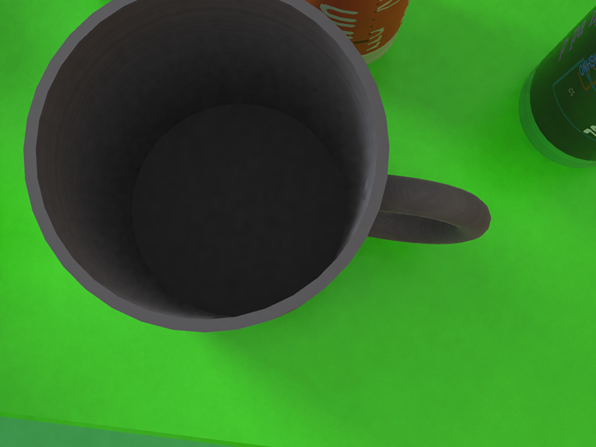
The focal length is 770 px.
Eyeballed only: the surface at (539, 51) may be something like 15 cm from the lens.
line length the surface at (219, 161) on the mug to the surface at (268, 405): 9 cm
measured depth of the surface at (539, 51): 31 cm
